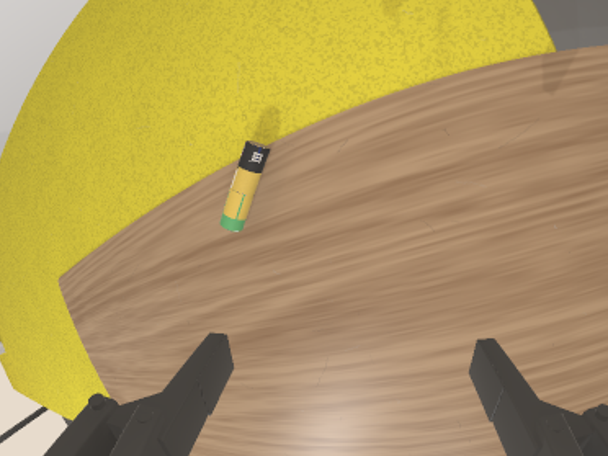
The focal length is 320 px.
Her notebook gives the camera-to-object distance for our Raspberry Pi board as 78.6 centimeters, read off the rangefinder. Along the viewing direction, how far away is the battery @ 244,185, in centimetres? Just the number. 16.9
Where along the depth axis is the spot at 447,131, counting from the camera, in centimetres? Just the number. 13.6
